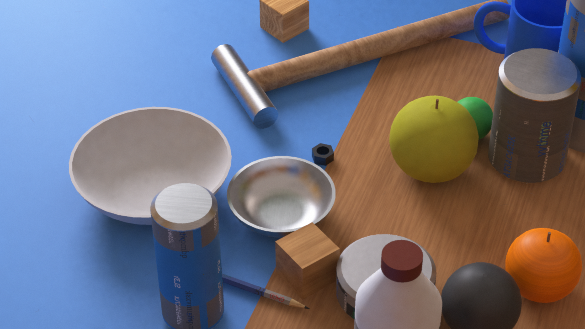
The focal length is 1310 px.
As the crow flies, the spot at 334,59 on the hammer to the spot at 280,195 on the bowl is 19.1 centimetres.
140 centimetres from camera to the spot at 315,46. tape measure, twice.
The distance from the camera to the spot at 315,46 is 140 centimetres.
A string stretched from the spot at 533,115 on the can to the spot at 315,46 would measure 30.3 centimetres.
